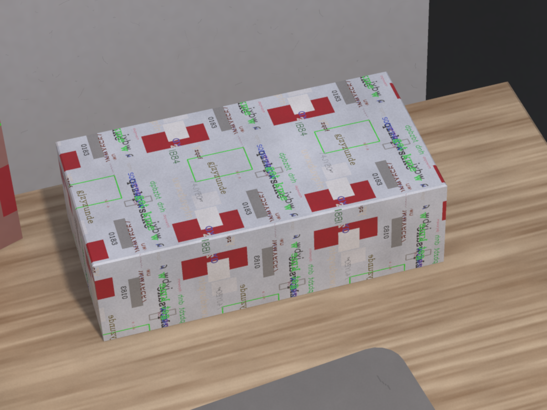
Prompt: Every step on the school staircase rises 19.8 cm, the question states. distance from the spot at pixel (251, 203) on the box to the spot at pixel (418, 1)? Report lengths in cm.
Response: 34.1 cm

